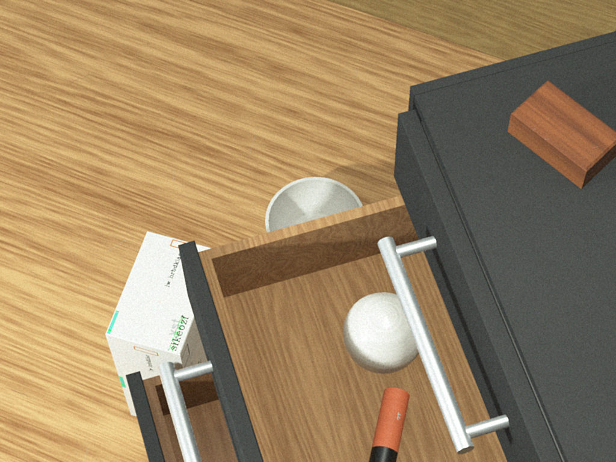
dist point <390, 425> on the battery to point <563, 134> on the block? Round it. 0.24m
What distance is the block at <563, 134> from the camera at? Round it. 0.9m
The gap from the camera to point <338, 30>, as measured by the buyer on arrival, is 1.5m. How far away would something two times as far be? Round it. 3m
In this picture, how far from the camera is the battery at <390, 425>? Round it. 0.98m
